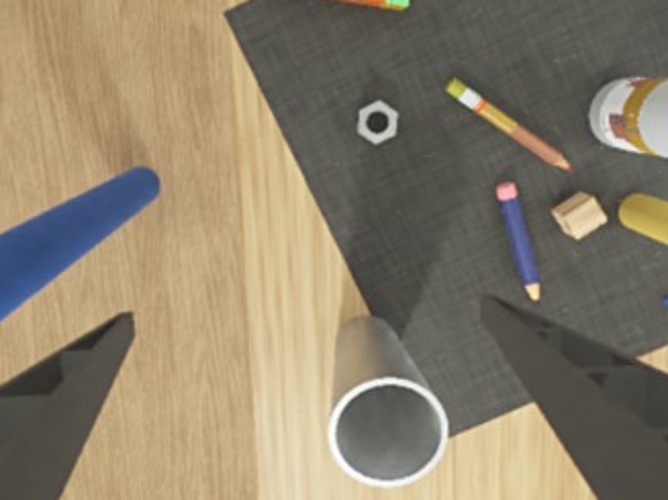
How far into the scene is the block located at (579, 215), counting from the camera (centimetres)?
41.1 cm
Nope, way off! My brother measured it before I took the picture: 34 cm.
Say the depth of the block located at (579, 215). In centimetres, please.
34 cm
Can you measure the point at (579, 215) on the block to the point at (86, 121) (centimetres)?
94.6 cm
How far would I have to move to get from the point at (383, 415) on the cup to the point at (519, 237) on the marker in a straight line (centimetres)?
13 cm
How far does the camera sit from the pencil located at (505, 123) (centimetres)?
33.3 cm
